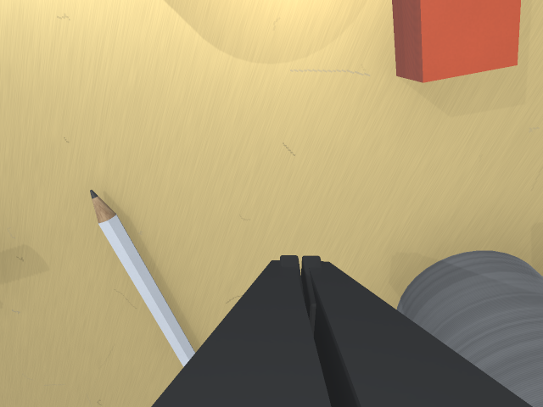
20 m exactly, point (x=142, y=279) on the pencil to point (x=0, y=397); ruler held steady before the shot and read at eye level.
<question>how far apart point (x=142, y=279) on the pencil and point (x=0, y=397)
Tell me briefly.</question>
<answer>That 20 m doesn't fit this picture. I'd estimate 0.156 m.</answer>
